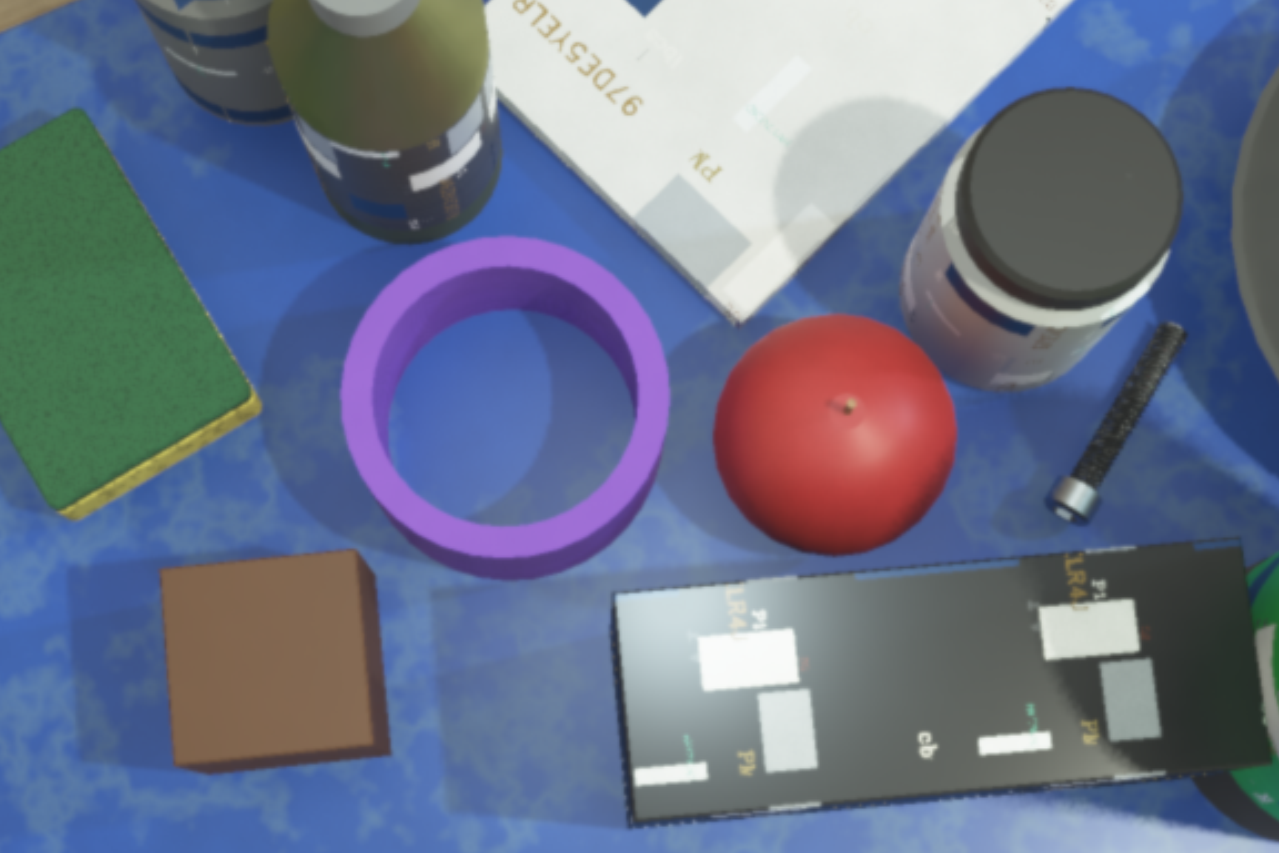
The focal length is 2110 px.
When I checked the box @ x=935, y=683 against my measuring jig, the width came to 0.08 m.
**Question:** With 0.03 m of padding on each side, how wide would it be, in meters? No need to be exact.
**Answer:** 0.14

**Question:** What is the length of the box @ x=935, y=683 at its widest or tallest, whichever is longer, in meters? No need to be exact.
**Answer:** 0.22

